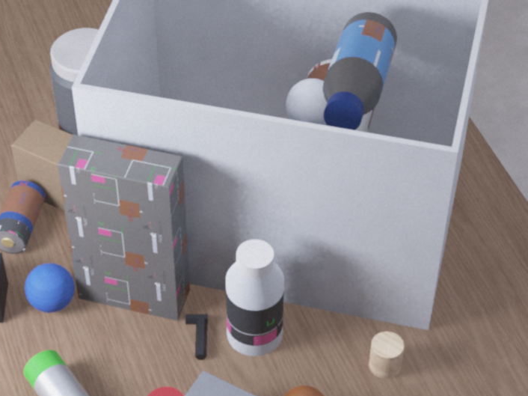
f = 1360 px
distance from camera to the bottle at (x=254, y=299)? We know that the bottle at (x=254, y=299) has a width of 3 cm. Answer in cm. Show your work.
Actual size ≈ 3.0 cm (as stated)
Edges: (226, 297), (283, 297)
Apparent size = 283 - 226 = 57 px
Distance from the camera = focal length * actual size / apparent size = 1360 * 3.0 / 57 = 71.6 cm
